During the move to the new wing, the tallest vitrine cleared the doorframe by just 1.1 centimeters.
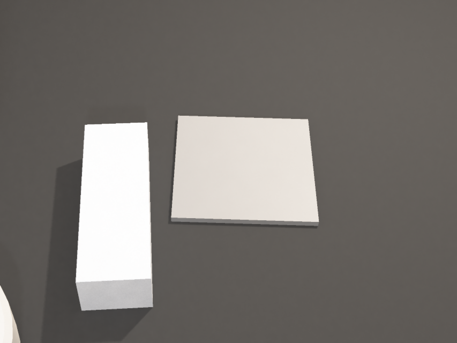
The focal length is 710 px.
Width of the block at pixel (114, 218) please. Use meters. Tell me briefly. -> My estimate is 0.046 metres.
